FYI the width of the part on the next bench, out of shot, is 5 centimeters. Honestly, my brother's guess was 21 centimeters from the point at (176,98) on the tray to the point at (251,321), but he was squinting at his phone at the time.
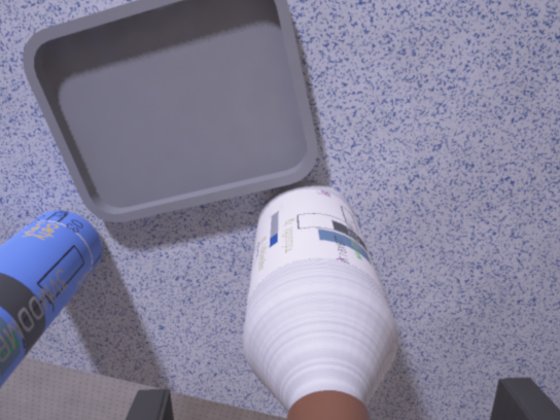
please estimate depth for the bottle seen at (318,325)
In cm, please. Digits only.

17

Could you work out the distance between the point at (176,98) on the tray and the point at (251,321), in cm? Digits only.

15

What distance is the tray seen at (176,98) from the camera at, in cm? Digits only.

27

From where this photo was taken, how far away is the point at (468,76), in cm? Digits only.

27

